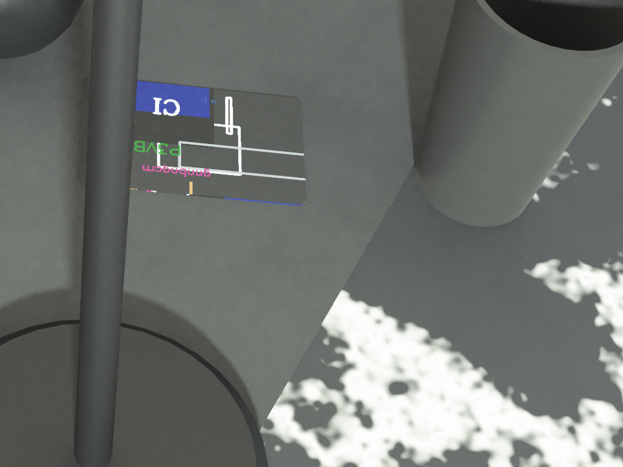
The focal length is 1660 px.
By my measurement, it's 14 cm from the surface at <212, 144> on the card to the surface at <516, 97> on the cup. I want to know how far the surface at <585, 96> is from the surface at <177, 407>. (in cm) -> I get 19.5 cm.
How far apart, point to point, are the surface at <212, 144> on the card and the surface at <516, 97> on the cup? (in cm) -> It comes to 14 cm.
